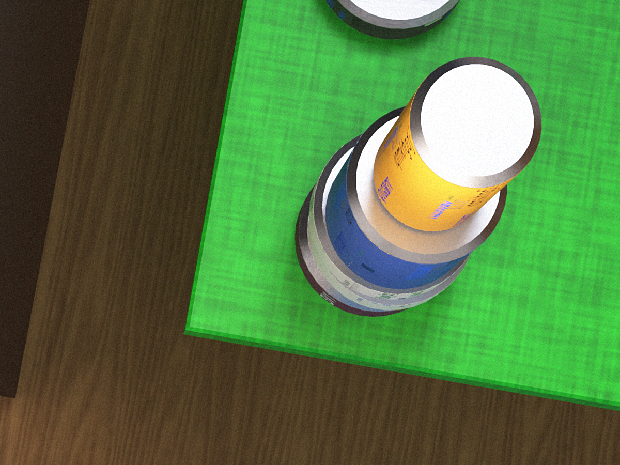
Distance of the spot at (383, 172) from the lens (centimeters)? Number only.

99.2

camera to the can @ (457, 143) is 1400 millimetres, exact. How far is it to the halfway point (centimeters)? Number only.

70

